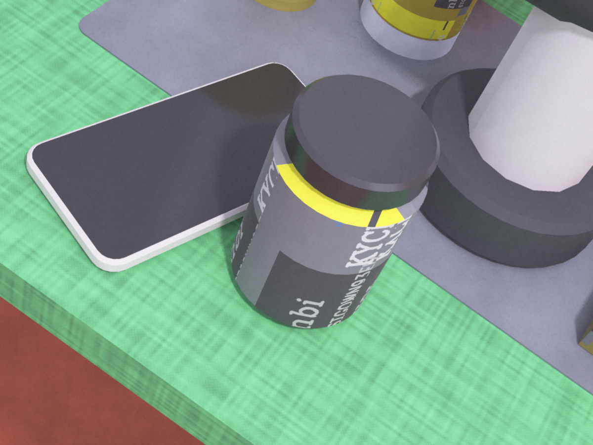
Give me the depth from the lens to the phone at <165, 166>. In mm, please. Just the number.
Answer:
441
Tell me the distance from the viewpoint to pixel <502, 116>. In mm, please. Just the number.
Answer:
445
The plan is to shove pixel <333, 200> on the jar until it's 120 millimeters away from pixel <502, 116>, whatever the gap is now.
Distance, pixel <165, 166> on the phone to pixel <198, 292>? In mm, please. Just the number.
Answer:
64
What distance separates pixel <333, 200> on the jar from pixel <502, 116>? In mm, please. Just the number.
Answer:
128
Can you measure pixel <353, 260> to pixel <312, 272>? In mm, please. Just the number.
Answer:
18
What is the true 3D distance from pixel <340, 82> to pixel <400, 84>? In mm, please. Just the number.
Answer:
168
